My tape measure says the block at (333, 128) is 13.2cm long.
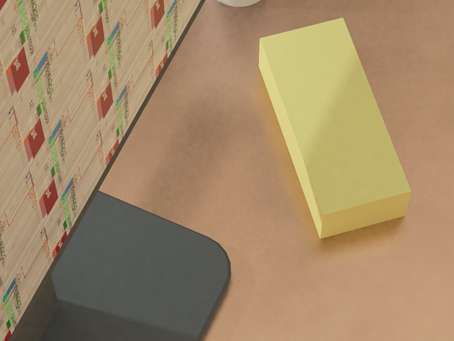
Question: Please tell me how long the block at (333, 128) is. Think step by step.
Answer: Real span ≈ 13.2 cm, as given
Answer: 13.2 cm
